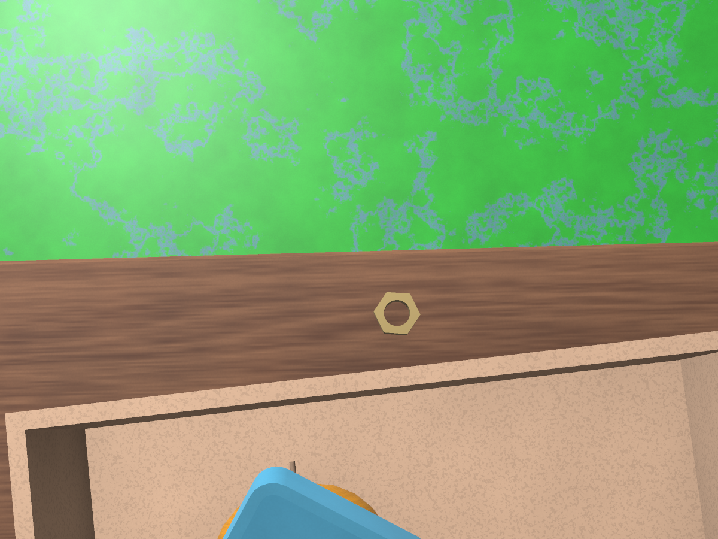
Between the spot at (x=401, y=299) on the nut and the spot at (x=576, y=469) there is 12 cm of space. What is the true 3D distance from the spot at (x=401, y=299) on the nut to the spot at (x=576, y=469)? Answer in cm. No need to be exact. 12
